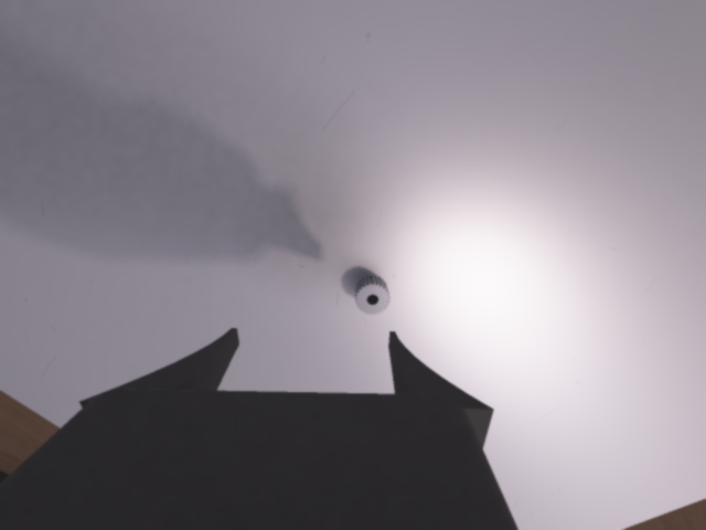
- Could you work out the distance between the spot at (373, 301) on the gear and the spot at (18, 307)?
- 9.4in
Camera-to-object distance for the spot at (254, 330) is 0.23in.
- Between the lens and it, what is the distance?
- 0.23in can't be right. It looks like about 7.5in.
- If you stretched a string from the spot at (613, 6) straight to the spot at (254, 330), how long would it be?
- 10.4in
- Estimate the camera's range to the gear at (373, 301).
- 6.7in
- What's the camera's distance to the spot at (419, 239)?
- 6.6in
